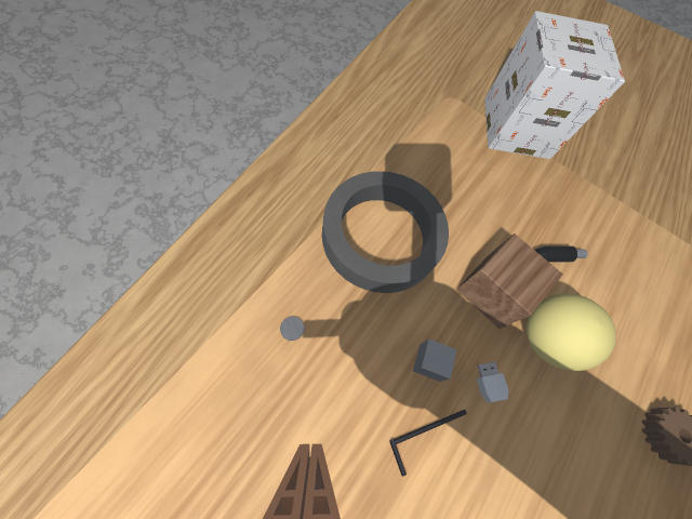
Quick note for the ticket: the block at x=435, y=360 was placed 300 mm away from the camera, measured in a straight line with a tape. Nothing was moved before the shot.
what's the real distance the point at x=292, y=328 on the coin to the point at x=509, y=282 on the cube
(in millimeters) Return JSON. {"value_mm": 196}
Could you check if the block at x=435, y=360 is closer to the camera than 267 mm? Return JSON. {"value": false}
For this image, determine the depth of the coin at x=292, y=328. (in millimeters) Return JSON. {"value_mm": 321}
